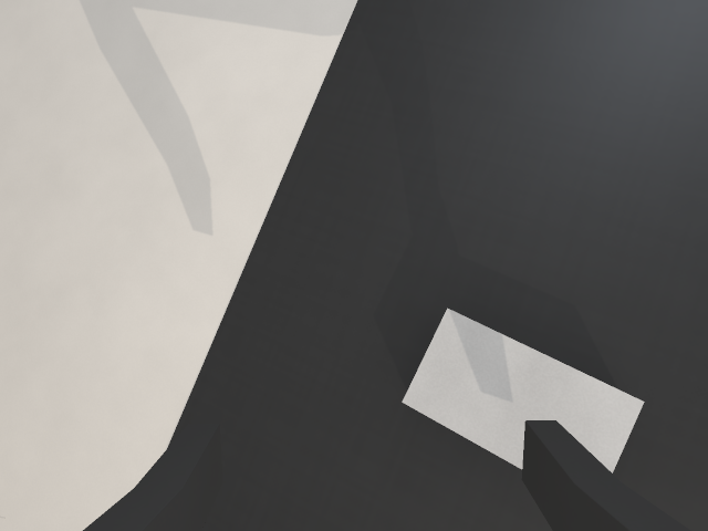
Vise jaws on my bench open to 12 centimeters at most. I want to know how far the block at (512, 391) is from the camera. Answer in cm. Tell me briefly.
It's roughly 15 cm from the lens.
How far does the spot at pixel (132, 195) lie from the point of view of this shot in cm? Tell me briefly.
I'd estimate 23.1 cm.
